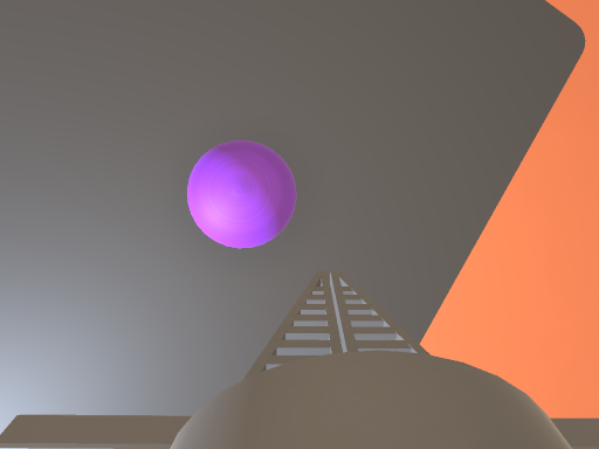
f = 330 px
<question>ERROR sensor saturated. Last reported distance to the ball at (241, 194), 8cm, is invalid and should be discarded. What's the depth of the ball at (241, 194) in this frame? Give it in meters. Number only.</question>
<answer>0.173</answer>
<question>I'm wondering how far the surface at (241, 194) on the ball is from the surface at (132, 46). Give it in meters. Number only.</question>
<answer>0.15</answer>
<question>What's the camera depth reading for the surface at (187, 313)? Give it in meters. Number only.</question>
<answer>0.236</answer>
